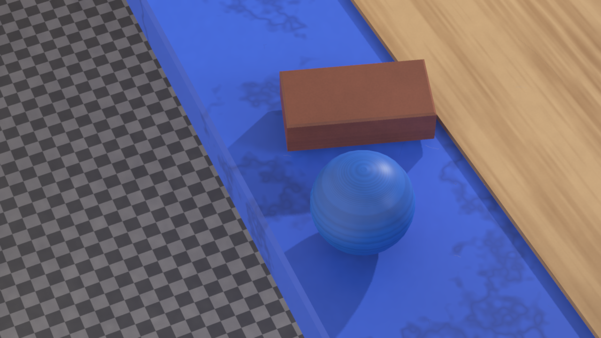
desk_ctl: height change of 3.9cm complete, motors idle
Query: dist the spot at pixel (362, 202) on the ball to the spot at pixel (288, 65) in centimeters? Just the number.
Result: 11
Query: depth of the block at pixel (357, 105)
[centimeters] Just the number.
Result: 58
